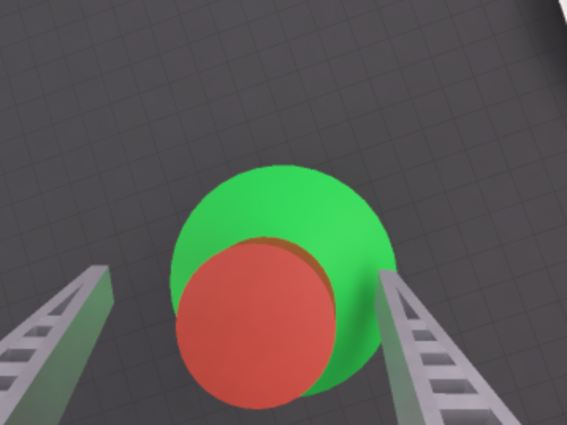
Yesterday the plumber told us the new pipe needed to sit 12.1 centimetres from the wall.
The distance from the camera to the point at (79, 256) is 24.8 centimetres.
